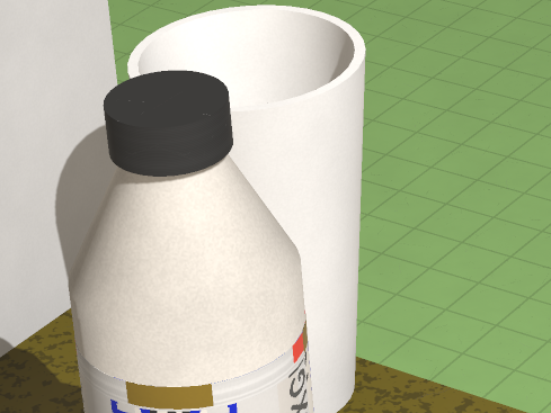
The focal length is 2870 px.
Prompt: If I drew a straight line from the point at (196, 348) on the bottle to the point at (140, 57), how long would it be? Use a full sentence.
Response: The distance from the point at (196, 348) on the bottle to the point at (140, 57) is 0.148 m.

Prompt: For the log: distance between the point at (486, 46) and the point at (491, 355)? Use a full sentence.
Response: As the crow flies, the point at (486, 46) to the point at (491, 355) is 0.601 m.

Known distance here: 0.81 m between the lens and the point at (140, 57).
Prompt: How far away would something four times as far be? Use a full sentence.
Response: That would be 3.24 m.

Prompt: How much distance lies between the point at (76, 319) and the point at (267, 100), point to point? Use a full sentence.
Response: The 3D distance between the point at (76, 319) and the point at (267, 100) comes to 0.159 m.

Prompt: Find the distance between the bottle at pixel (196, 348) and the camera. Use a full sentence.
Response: The z-distance from the camera to the bottle at pixel (196, 348) is 0.685 m.

